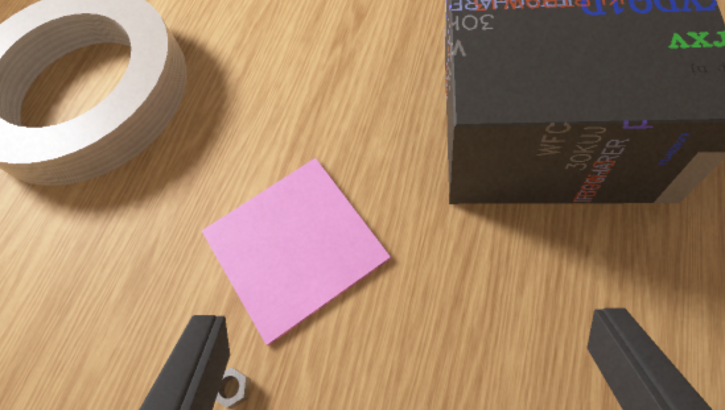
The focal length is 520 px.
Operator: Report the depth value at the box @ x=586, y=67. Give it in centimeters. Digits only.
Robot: 18.3
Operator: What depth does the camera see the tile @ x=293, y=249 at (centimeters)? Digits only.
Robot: 23.7
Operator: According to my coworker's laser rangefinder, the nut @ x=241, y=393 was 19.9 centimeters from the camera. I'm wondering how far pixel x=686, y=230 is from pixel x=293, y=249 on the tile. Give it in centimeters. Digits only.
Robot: 16.1
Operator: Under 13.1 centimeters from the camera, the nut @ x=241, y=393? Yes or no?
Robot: No
